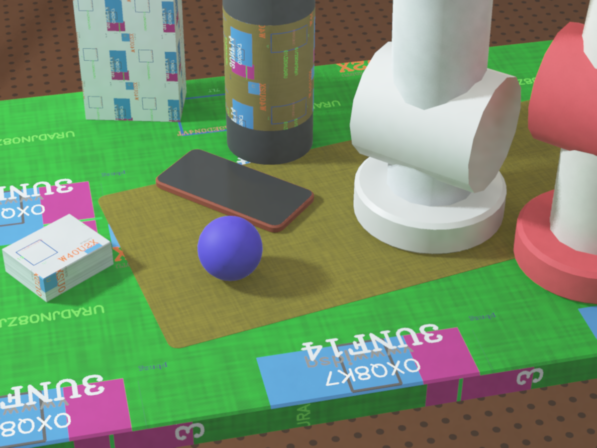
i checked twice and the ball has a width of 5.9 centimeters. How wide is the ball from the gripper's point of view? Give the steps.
Actual span = 5.9 cm (your figure)
So the width is 5.9 cm.
